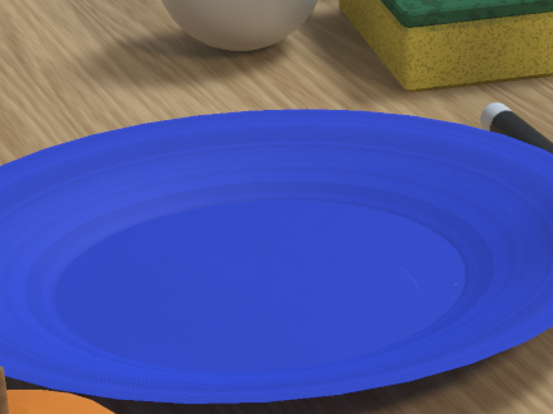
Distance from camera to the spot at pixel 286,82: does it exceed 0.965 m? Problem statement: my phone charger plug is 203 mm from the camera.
No
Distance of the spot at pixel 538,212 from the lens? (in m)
Looks like 0.621 m.
